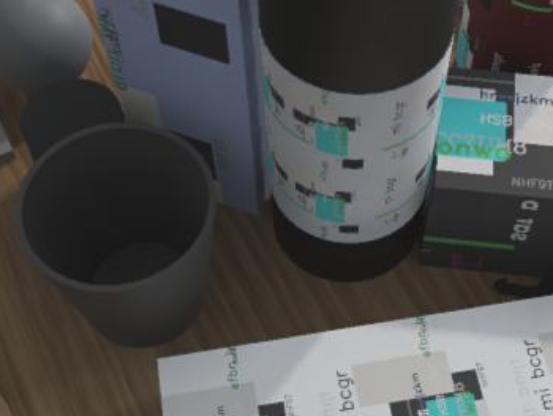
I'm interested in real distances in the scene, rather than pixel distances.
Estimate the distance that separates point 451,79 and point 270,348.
I get 151 mm.
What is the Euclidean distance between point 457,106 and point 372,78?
I'd say 112 mm.
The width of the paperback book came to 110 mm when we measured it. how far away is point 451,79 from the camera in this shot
It's about 469 mm away.
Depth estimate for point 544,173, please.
440 mm or so.
